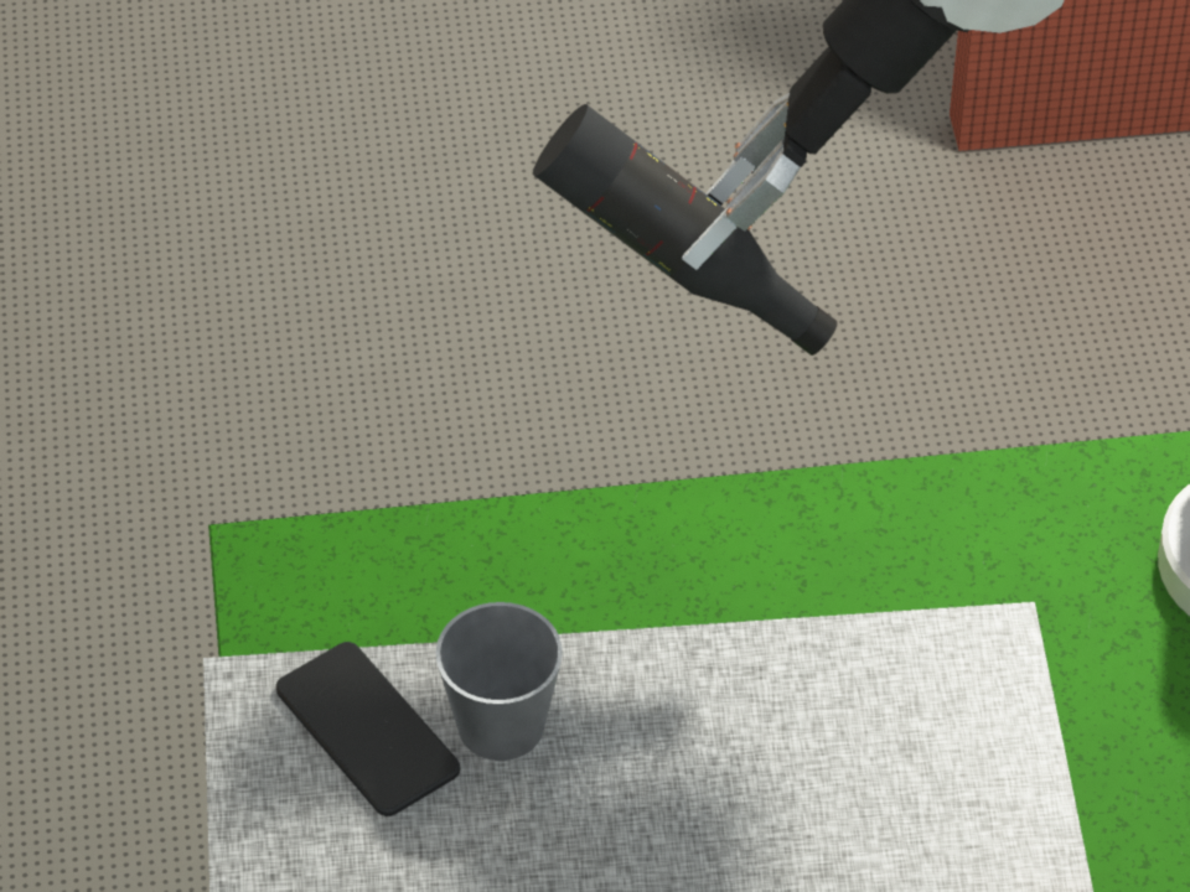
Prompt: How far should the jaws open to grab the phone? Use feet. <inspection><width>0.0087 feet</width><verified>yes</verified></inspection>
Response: Roughly 0.2 feet. The 0.0087 feet figure must have the wrong number or unit.

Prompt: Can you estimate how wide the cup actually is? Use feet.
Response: 0.3 feet

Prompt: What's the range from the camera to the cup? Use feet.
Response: 8.9 feet

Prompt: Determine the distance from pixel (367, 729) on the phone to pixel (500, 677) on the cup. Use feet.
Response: 0.3 feet

